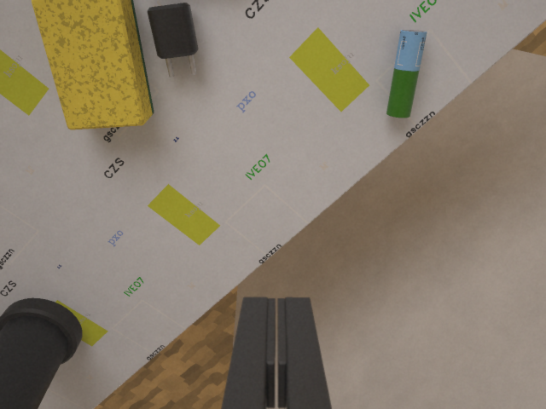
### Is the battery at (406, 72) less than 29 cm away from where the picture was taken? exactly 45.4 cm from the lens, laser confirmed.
No

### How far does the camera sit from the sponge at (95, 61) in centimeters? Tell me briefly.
The camera is 42.1 cm from the sponge at (95, 61).

